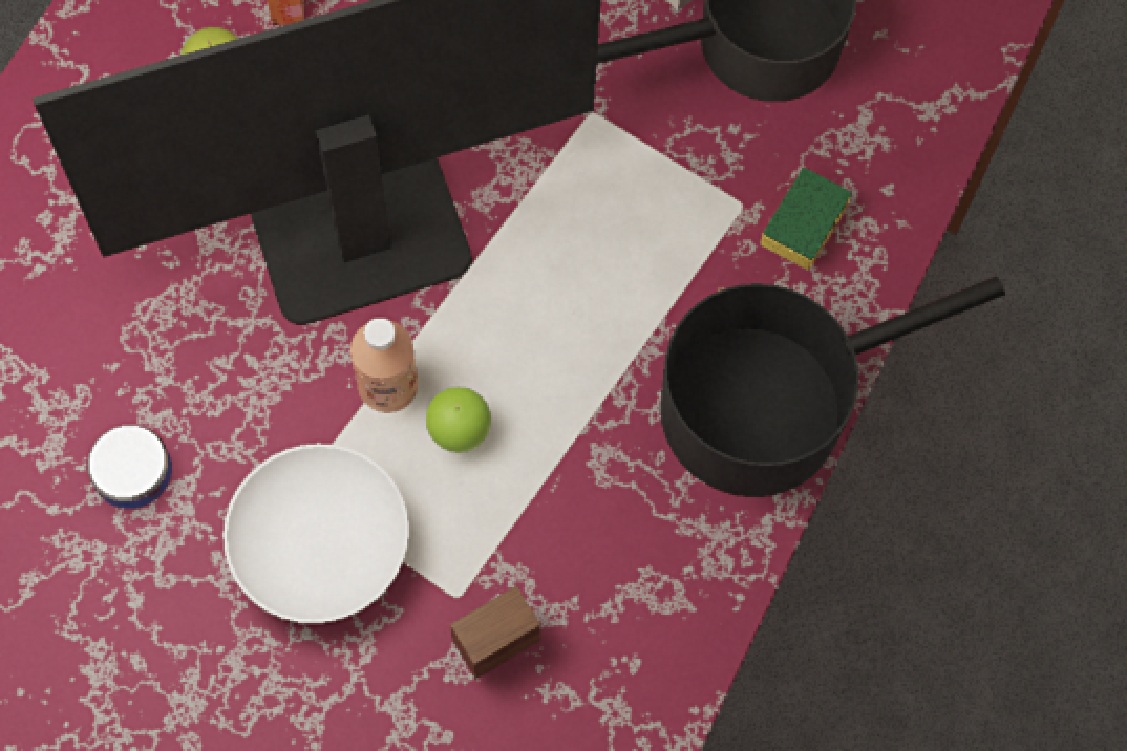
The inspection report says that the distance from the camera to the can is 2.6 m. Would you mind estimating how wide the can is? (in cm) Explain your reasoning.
Distance: about 260.0 cm (your figure)
Edge pixels: (100, 495), (158, 437)
Apparent size = sqrt((158 - 100)^2 + (495 - 437)^2) = 82 px
Focal length: about 2060 px
Actual size = distance * apparent size / focal length = 260.0 * 82 / 2060 = 10.3 cm
